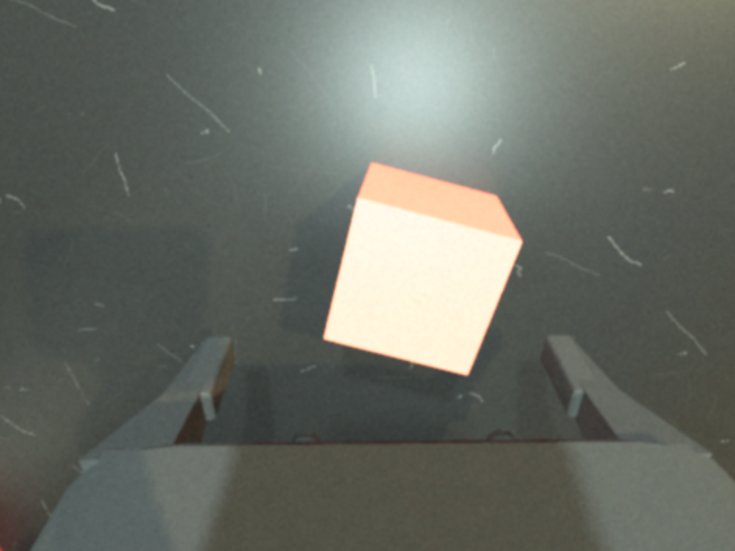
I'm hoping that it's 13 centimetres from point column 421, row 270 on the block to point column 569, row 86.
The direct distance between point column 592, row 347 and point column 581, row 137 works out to 7 centimetres.
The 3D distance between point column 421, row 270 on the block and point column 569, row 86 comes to 6.6 centimetres.
